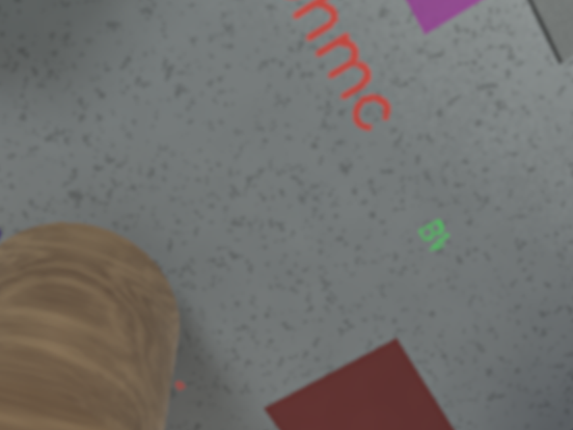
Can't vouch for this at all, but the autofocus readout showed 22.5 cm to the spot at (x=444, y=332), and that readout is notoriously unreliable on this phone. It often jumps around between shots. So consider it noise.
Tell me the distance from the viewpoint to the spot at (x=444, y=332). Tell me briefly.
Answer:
I'd say 15.4 cm.
